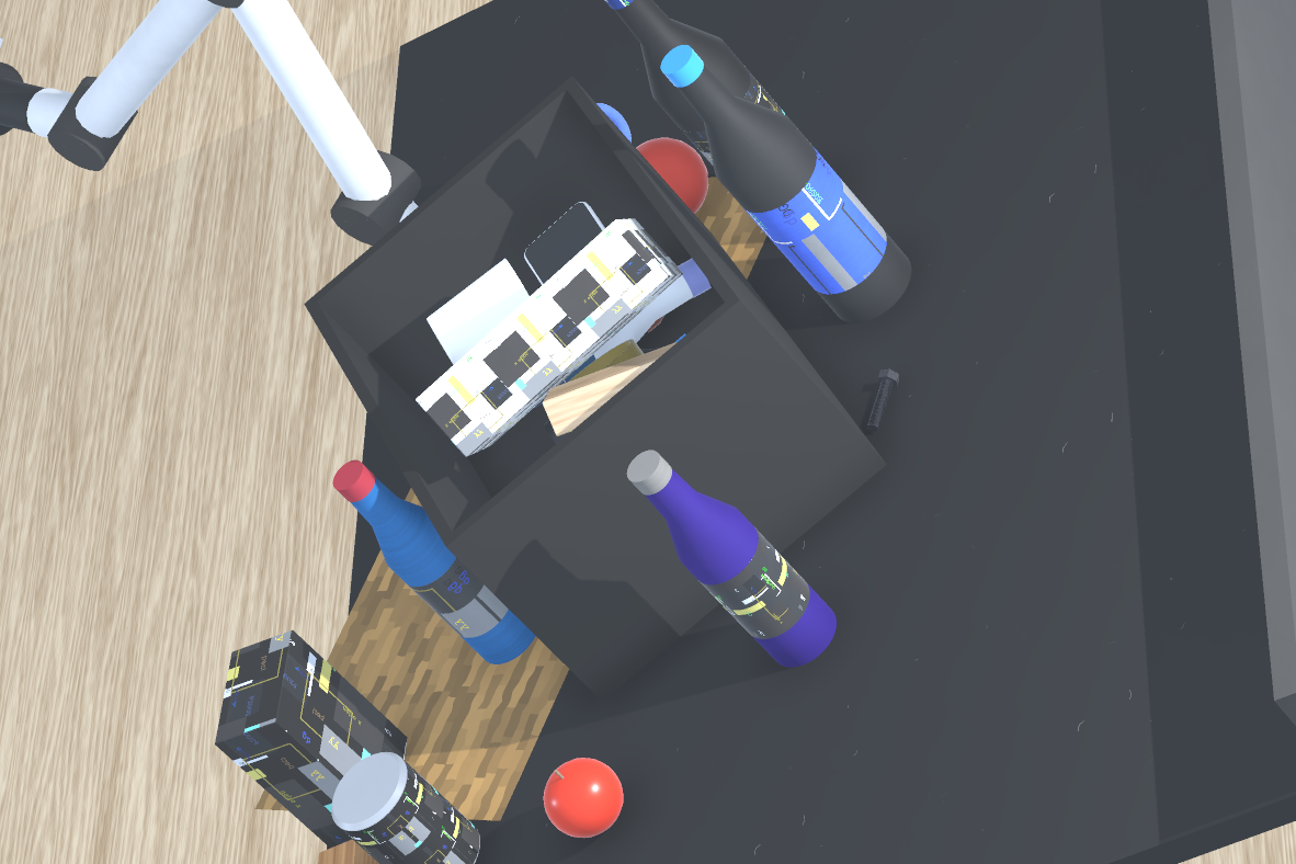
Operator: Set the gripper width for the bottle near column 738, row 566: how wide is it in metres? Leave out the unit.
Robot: 0.06
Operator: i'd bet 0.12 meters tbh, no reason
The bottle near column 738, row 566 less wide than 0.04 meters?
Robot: nope
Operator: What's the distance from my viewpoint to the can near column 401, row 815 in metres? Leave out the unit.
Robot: 3.55
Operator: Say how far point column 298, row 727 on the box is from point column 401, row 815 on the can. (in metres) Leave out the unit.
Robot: 0.13
